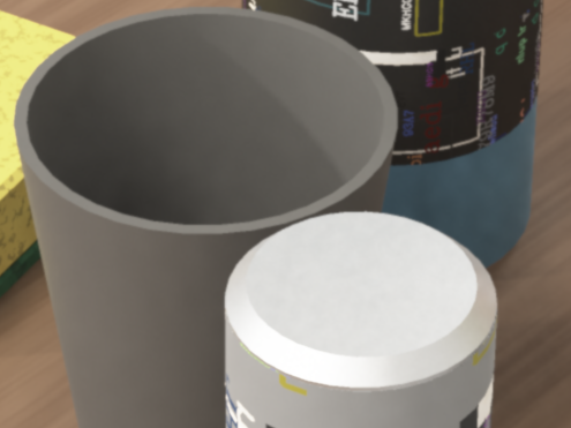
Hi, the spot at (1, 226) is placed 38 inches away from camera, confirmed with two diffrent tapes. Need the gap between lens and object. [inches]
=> 38 inches, as you mentioned.
